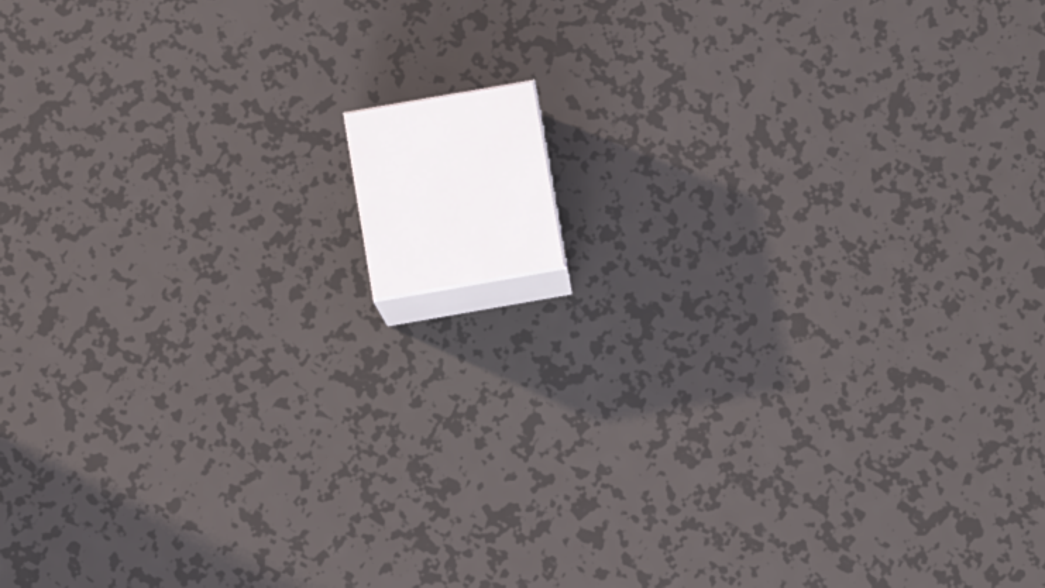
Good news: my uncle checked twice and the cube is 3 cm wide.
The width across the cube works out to 3 cm.
